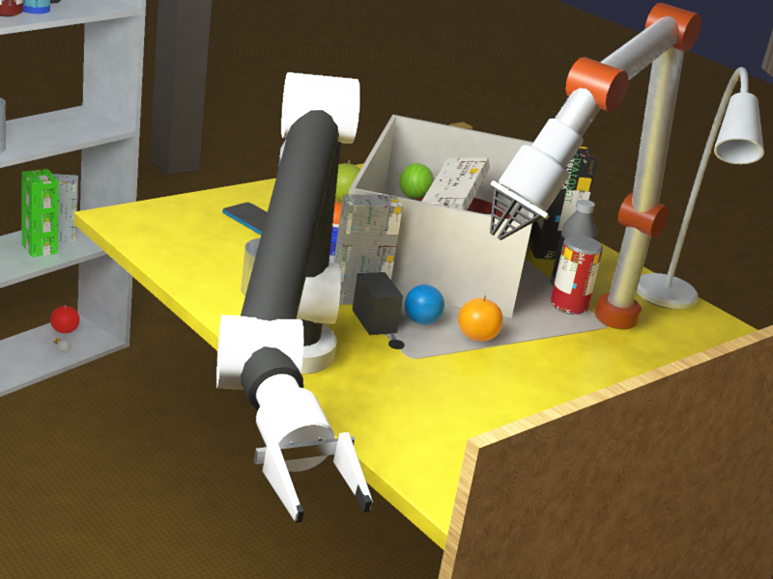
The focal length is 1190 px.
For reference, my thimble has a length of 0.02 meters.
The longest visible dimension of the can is 0.13 meters.
